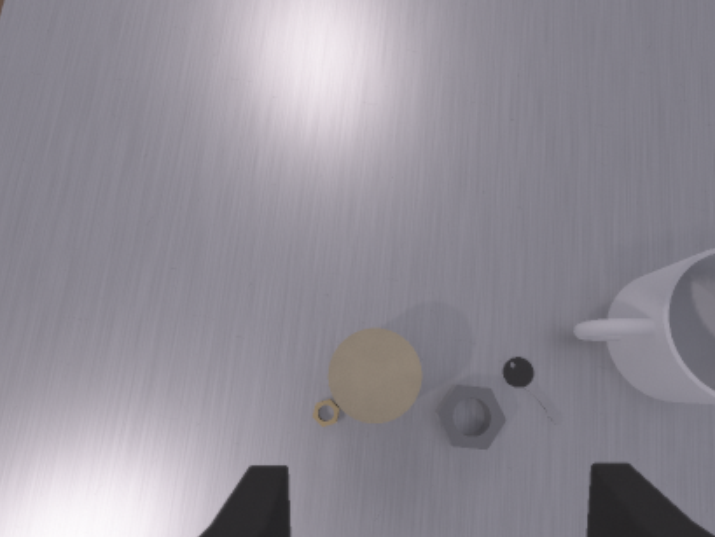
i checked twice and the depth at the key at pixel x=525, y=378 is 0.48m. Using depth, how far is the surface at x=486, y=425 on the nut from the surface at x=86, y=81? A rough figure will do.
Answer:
The surface at x=486, y=425 on the nut and the surface at x=86, y=81 are 0.53m apart.
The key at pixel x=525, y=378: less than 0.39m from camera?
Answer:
No.
